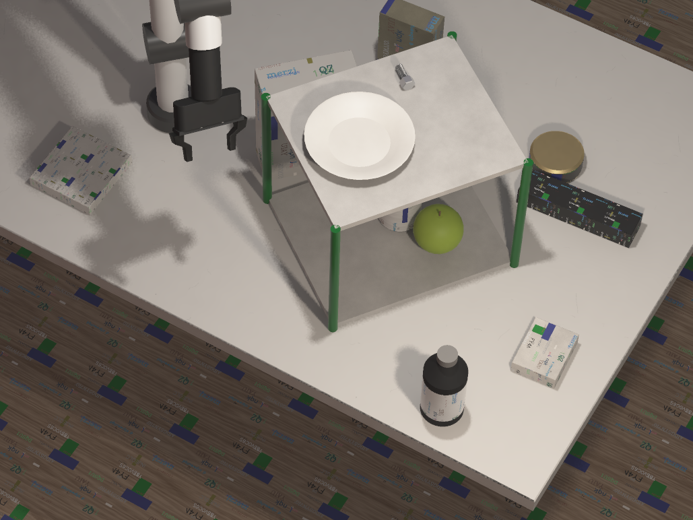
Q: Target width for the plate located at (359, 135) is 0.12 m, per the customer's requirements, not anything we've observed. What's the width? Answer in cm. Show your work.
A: Depth ~ 334.2 cm
Opposite edges: (304, 135), (414, 135)
Span in pixels = 414 - 304 = 110 px
Focal length ~ 2310 px
Real span = depth * span in pixels / focal length = 334.2 * 110 / 2310 = 15.9 cm
